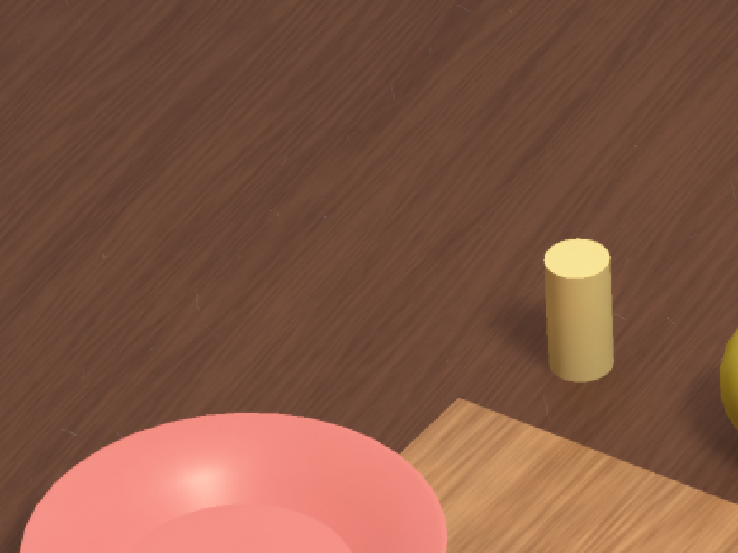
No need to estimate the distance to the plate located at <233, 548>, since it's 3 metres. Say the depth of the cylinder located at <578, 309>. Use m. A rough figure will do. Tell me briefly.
The camera sees the cylinder located at <578, 309> at a depth of 3.1 metres.

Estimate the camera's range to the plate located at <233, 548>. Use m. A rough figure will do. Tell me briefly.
The camera is separated from the plate located at <233, 548> by 3 metres.

